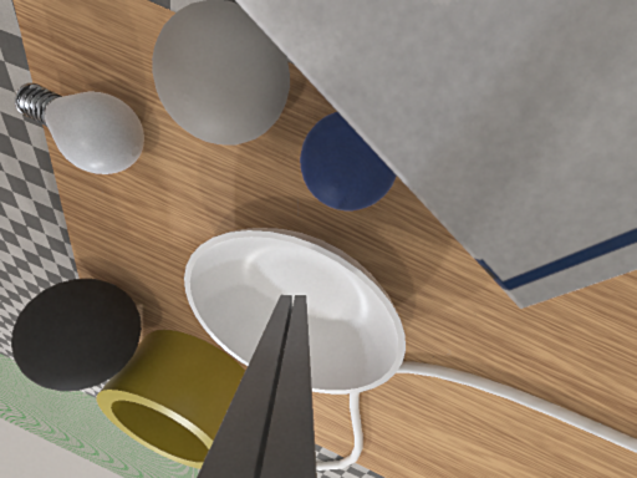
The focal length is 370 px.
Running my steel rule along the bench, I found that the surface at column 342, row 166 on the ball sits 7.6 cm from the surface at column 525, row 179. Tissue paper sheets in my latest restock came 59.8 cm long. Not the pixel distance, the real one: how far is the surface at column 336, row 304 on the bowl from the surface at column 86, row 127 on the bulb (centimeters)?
12.7
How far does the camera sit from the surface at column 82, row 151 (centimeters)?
13.6
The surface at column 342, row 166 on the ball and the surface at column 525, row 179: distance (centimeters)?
7.6
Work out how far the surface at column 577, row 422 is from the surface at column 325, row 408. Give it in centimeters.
14.8
